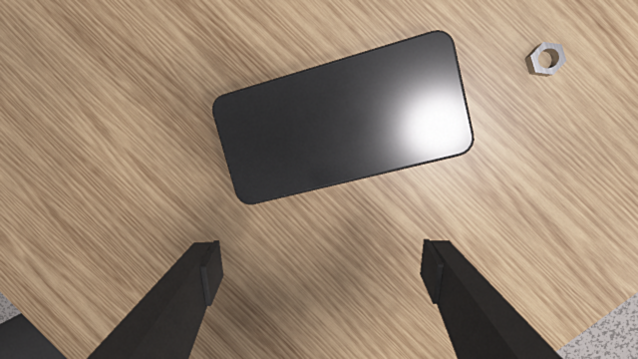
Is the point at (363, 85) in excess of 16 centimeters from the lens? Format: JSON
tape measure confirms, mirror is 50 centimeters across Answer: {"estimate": true}
